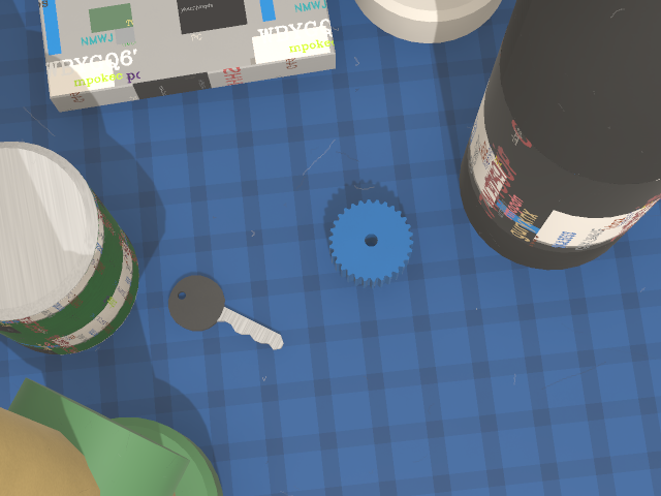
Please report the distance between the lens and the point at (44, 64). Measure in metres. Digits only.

0.613

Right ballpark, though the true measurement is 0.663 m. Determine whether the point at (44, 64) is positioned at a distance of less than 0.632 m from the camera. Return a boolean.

false

